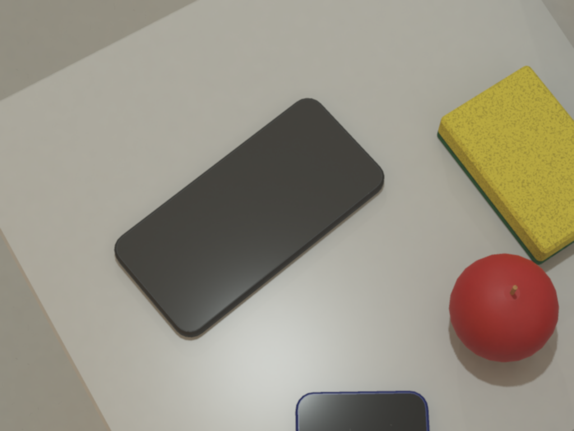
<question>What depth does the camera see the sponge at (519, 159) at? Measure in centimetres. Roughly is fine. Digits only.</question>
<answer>78</answer>
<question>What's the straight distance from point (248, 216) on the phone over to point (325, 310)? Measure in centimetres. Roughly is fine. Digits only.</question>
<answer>7</answer>
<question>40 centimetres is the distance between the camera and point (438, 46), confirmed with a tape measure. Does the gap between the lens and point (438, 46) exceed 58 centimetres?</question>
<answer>No.</answer>
